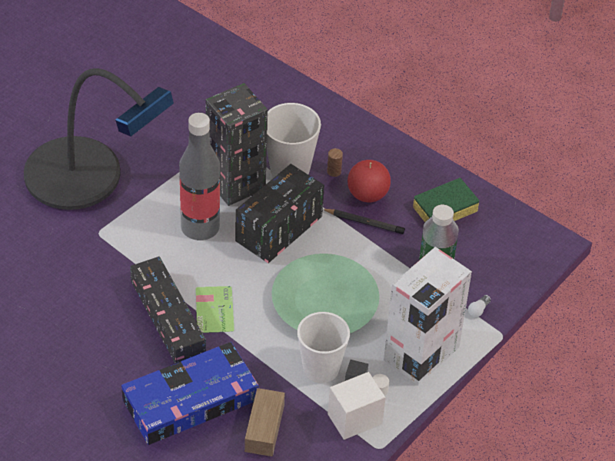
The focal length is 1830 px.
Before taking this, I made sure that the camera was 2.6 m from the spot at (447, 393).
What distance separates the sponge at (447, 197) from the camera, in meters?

2.81 m

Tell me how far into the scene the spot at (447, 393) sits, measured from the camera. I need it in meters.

2.6 m

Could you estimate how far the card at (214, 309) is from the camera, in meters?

2.68 m

